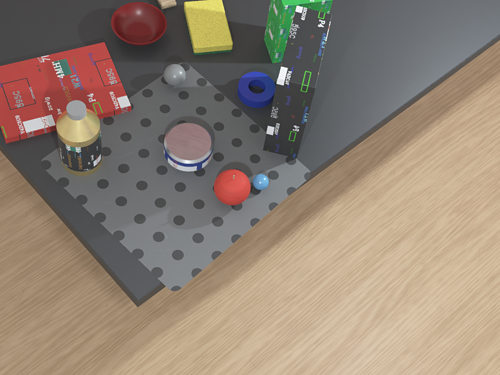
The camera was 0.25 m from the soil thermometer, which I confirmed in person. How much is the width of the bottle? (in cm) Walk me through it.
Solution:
Distance ≈ 144.4 cm
Opposite edges: (58, 140), (100, 136)
Apparent size = √((100 - 58)² + (140 - 136)²) = 42 px
Focal length ≈ 890 px
Physical size = distance · apparent size / focal length = 144.4 · 42 / 890 = 6.8 cm
